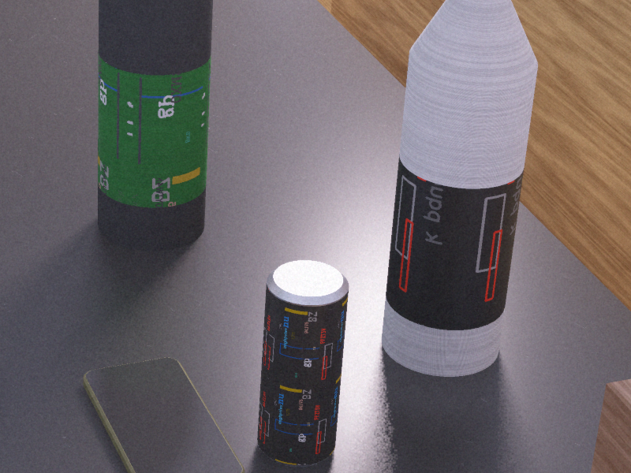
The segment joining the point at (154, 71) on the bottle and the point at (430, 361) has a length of 303 millimeters.
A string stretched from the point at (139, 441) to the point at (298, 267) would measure 162 millimeters.
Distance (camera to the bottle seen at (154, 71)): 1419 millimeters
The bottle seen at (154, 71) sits 1419 millimeters from the camera.
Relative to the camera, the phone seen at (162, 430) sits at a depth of 1265 millimeters.
